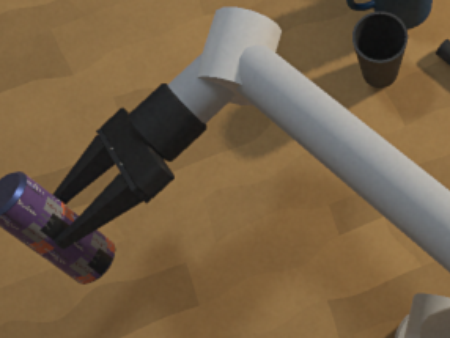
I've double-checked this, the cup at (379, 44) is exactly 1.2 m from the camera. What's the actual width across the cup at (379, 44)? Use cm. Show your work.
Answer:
Distance from the camera = 120.0 cm (given)
Edge pixels: (356, 49), (405, 49)
Size in the image = 405 - 356 = 49 px
Focal length ≈ 990 px
Physical size = distance from the camera × size in the image / focal length = 120.0 × 49 / 990 = 5.9 cm
